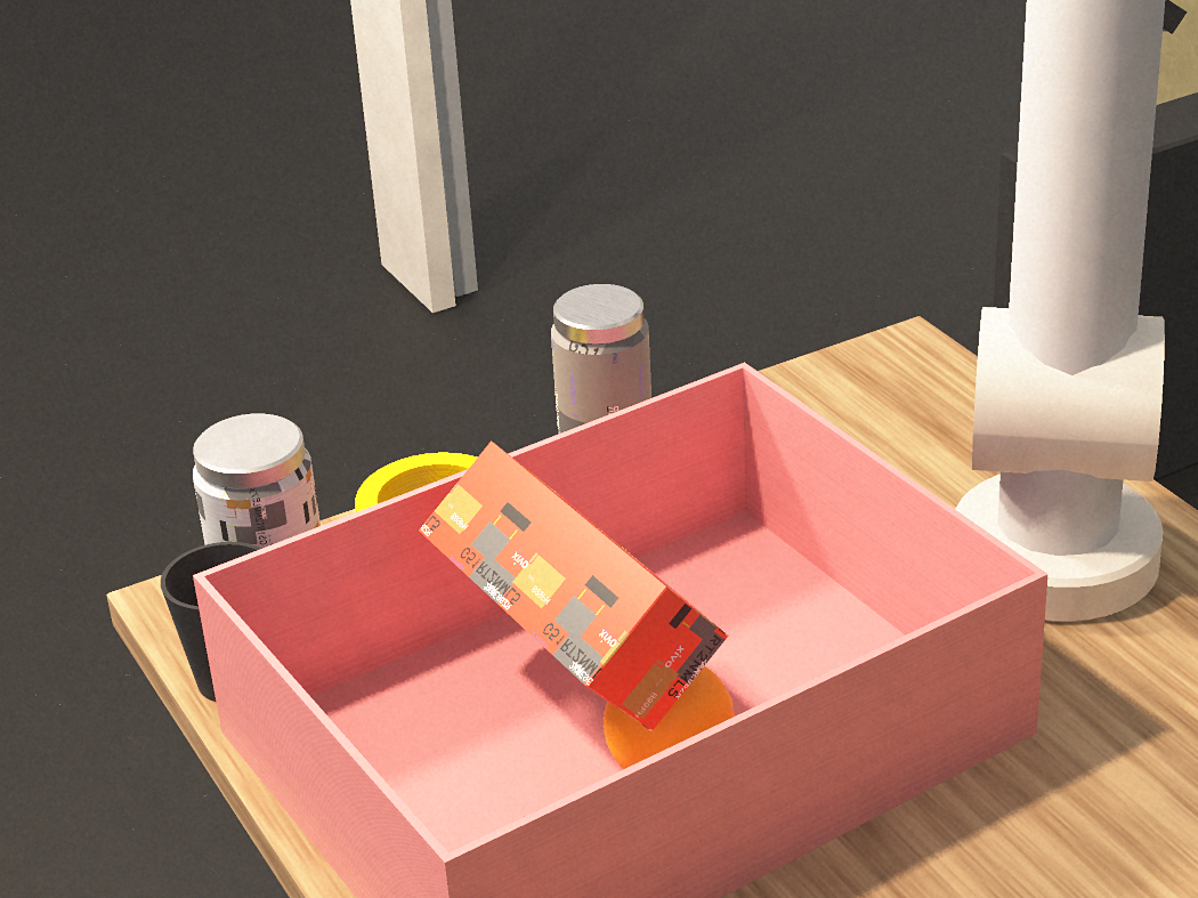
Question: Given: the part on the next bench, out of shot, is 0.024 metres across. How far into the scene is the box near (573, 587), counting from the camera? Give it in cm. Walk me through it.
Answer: True size ≈ 7.1 cm
Edges: (530, 635), (611, 538)
Size in pixels = √((611 - 530)² + (635 - 538)²) = 126 px
Focal length ≈ 2250 px
Depth = focal length × true size / size in pixels = 2250 × 7.1 / 126 = 126.8 cm
